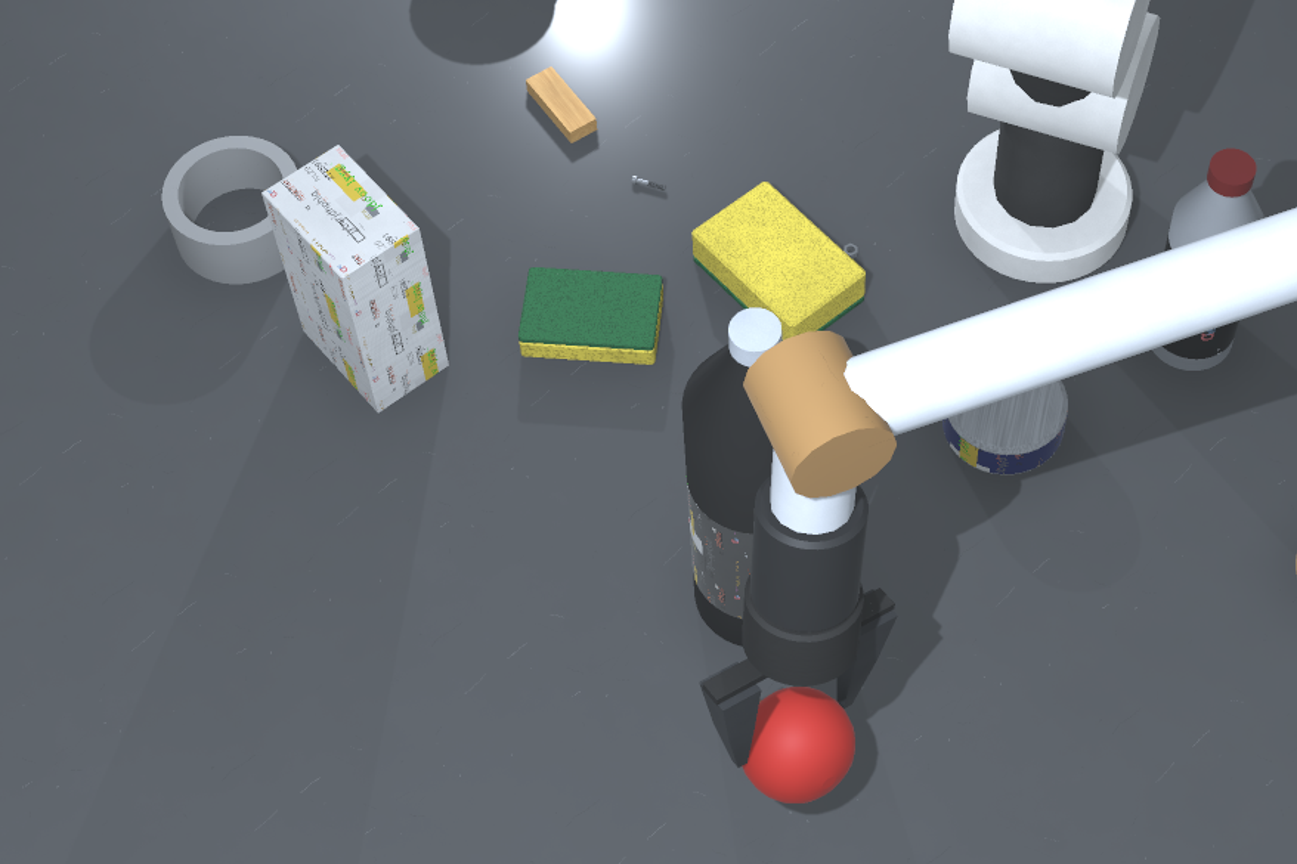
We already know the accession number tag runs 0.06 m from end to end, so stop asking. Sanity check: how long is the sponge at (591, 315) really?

0.1 m

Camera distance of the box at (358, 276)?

1.56 m

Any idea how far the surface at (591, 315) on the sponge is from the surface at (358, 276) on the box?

0.2 m

